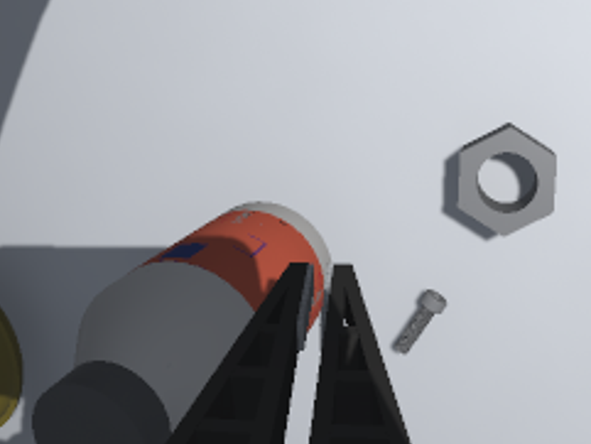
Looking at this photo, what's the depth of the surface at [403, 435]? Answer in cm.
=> I'd estimate 8.9cm.
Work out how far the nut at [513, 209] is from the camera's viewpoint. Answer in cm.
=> Approximately 23.6cm.
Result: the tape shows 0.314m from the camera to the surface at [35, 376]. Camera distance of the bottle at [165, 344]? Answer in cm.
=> That's 16.6cm.
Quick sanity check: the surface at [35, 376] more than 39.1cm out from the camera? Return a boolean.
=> False
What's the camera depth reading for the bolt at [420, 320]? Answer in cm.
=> The camera is 25.2cm from the bolt at [420, 320].
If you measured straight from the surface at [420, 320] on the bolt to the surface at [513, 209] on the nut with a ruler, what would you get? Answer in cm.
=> It comes to 5.2cm.
